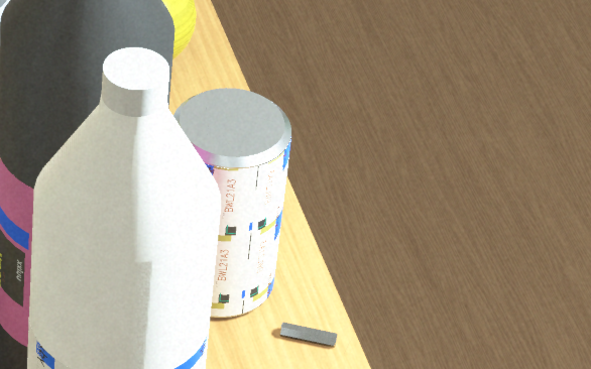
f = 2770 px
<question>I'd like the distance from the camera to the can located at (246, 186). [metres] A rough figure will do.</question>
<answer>About 1.5 meters</answer>
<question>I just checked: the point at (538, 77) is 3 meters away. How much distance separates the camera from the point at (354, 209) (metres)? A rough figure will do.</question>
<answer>About 2.8 meters</answer>
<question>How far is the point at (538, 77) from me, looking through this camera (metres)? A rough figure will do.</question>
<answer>3 meters</answer>
